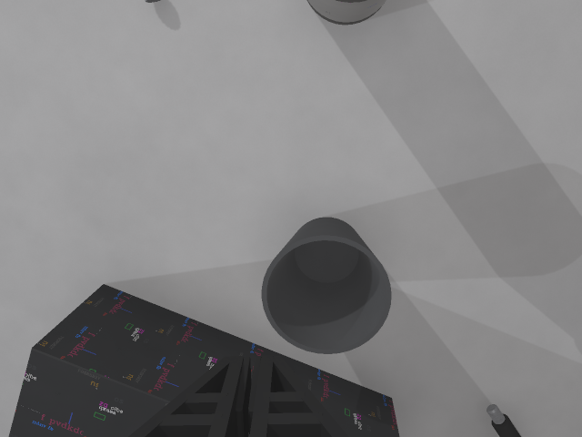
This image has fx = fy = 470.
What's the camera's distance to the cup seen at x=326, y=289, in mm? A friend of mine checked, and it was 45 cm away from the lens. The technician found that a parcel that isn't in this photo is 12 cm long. 450 millimetres.
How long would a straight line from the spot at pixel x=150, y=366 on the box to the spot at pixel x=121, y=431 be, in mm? 54 millimetres.
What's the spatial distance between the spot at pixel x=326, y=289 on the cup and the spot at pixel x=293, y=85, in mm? 191 millimetres.
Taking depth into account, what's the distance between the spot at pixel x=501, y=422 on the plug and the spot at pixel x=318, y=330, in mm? 236 millimetres.
